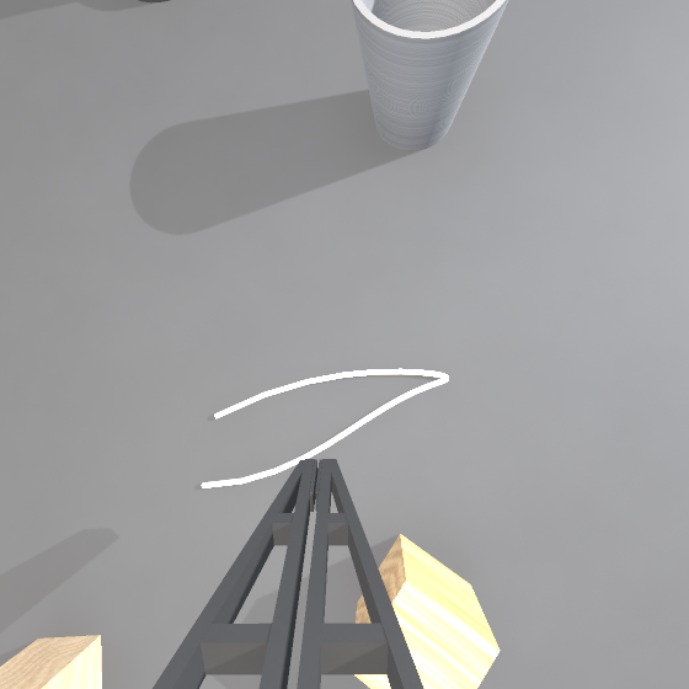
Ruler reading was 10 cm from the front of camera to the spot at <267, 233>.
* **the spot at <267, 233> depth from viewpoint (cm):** 10
